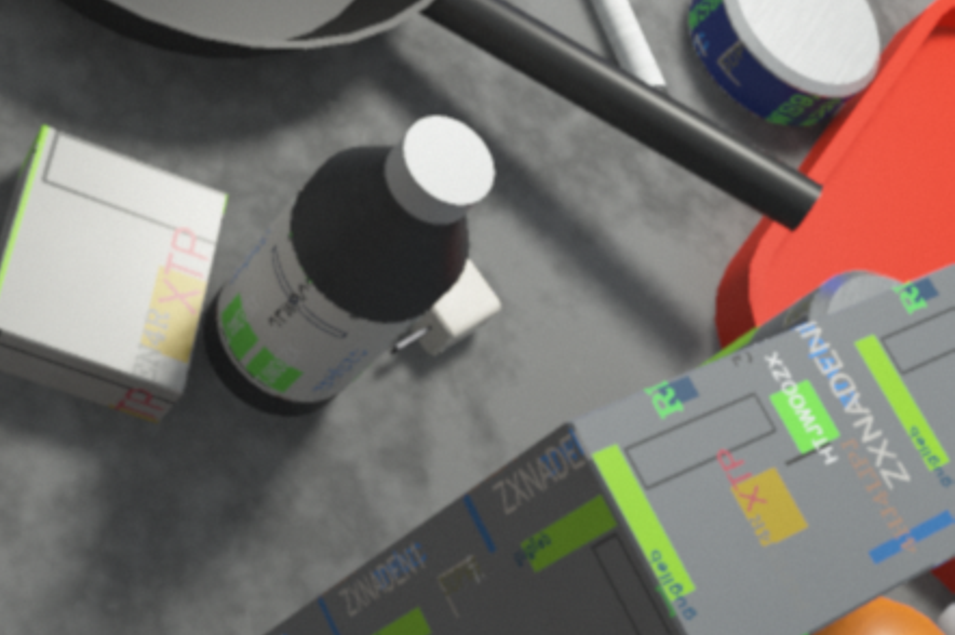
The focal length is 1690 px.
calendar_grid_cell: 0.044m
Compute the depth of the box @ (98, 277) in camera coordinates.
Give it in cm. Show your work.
True size ≈ 7.2 cm
Edge pixels: (1, 241), (202, 308)
Size in the image = sqrt((202 - 1)^2 + (308 - 241)^2) = 212 px
Depth = focal length * true size / size in the image = 1690 * 7.2 / 212 = 57.4 cm
